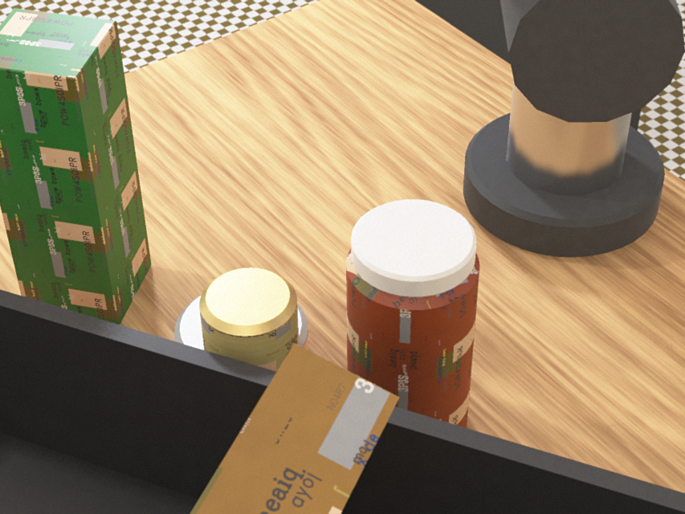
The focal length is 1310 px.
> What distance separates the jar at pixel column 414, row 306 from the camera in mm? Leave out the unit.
699
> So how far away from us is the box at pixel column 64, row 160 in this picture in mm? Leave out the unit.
790
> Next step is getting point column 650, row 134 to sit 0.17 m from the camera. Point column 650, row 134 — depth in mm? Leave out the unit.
2442
